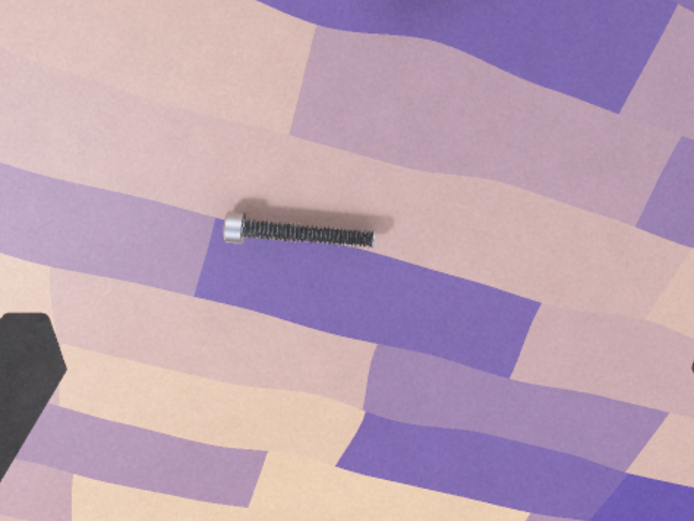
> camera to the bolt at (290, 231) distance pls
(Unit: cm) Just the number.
18.6
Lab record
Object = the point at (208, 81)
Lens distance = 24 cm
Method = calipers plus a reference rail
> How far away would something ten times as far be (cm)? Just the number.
240
